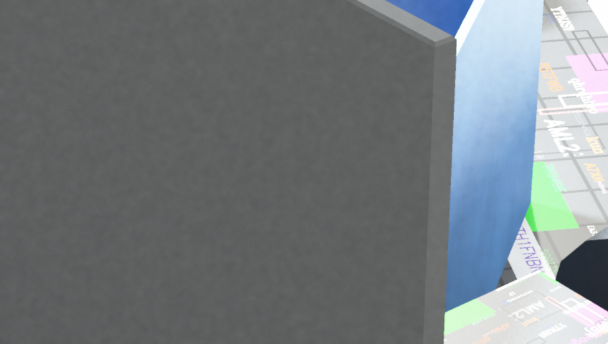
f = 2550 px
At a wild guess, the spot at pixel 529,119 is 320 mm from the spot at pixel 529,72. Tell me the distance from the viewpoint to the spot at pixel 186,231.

803 mm

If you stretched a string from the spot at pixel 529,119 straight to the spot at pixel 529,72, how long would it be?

37 mm

